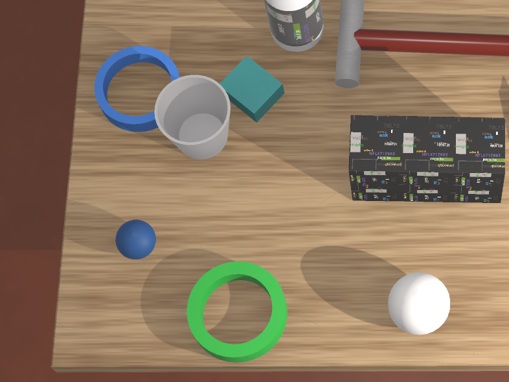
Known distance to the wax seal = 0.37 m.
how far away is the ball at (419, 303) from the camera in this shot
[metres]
About 1.5 m from the camera.
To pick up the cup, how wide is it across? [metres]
0.1 m
